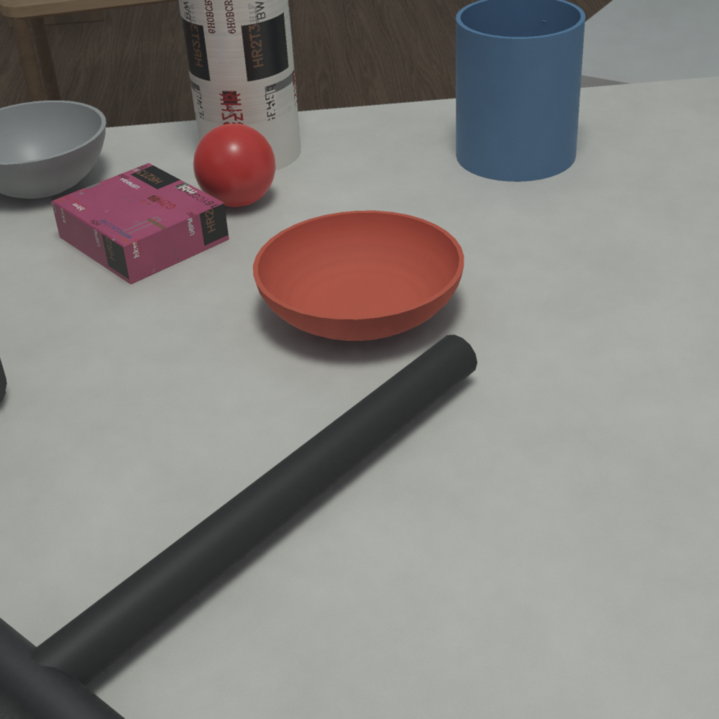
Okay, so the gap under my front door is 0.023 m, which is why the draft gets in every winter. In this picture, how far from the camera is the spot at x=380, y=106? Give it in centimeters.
91.8
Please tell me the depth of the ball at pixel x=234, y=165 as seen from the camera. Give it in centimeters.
75
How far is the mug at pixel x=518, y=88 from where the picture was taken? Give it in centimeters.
75.8
